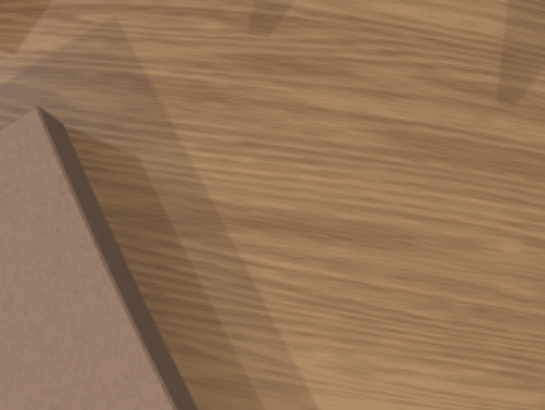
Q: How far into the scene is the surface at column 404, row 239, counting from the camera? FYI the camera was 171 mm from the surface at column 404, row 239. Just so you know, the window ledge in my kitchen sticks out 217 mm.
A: 171 mm.
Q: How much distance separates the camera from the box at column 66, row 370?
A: 149 mm.
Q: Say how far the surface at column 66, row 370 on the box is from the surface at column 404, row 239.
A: 106 mm.
